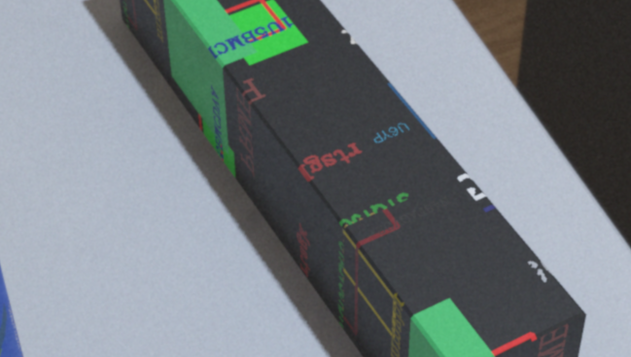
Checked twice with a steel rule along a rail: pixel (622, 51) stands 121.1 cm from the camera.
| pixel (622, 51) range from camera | 121.1 cm |
